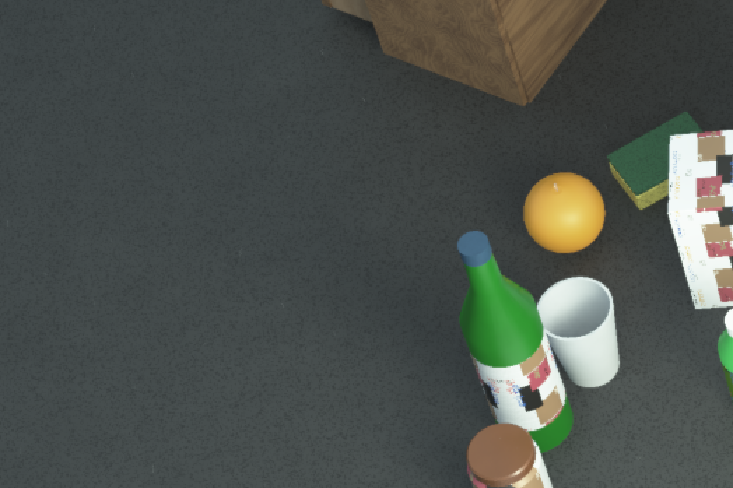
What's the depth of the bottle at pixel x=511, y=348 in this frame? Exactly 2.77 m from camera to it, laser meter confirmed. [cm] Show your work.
Depth = 277.0 cm, as given
Answer: 277.0 cm
